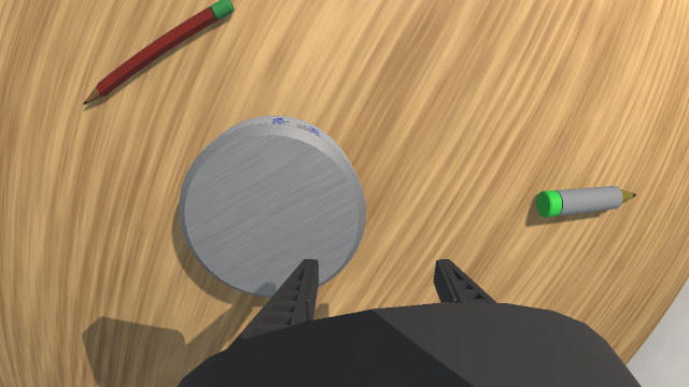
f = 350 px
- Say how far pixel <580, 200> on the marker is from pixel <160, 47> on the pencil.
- 25.5 centimeters.
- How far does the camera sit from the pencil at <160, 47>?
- 13.9 centimeters.
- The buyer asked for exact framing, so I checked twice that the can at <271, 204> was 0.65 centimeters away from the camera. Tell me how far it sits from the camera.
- 0.65 centimeters can't be right. It looks like about 14.4 centimeters.
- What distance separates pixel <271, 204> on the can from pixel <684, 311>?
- 51.7 centimeters.
